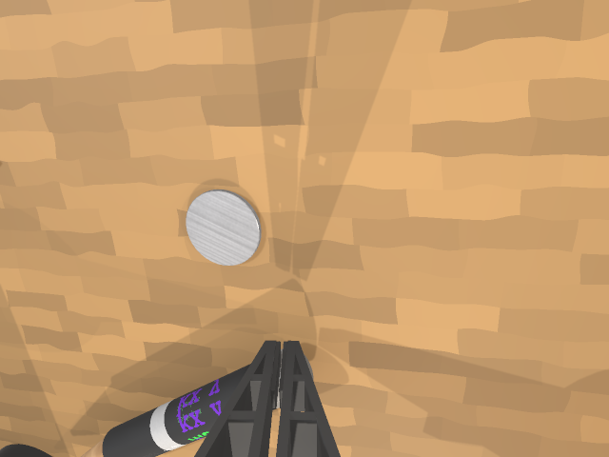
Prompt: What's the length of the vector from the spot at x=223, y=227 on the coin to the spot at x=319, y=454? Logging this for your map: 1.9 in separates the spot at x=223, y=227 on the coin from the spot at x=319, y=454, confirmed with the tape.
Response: 1.9 in

